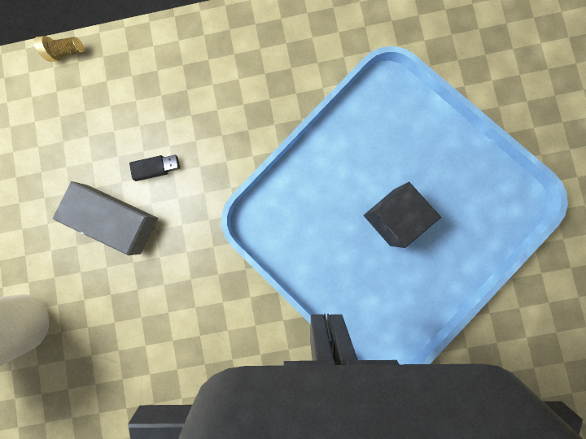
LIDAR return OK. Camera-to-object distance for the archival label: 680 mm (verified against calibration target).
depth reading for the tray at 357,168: 219 mm
